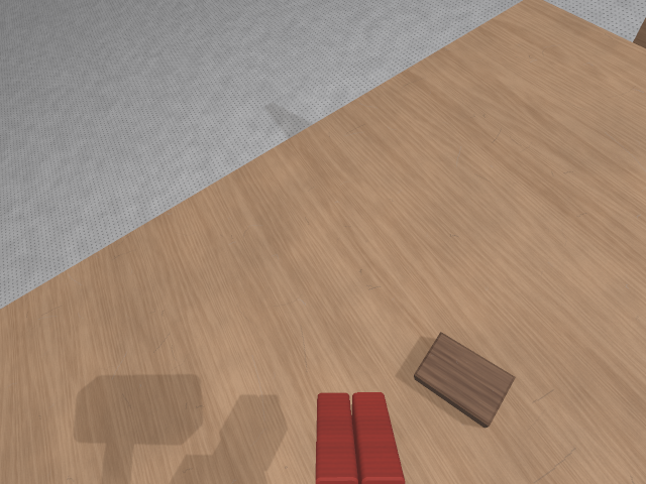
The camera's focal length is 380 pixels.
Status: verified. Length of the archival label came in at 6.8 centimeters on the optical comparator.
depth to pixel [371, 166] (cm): 29
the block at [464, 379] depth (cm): 19
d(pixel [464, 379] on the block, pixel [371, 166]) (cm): 17
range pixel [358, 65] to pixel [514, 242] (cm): 153
